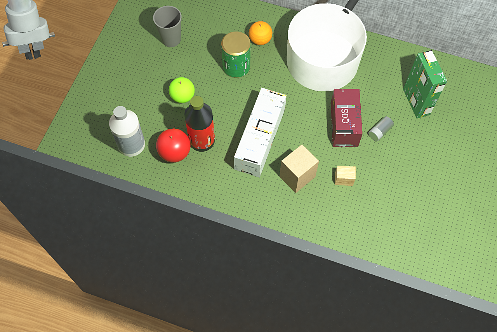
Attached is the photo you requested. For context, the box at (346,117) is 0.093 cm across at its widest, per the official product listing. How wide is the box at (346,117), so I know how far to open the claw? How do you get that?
0.093 cm can't be right, so I'll go by the picture.
Distance ≈ 161.4 cm
Edges: (331, 118), (361, 117)
Size in pixels = √((361 − 331)² + (118 − 117)²) = 30 px
Focal length ≈ 650 px
Real size = distance × size in pixels ÷ focal length = 161.4 × 30 ÷ 650 = 7.4 cm
